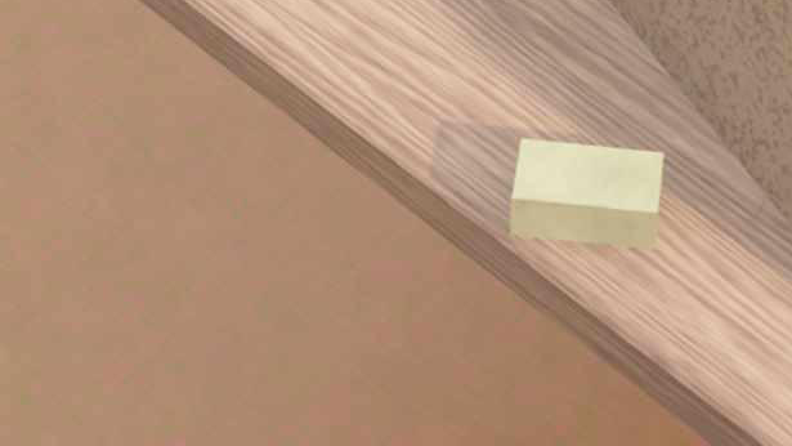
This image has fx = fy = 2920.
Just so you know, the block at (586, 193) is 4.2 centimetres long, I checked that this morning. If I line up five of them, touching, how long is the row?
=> 21 centimetres
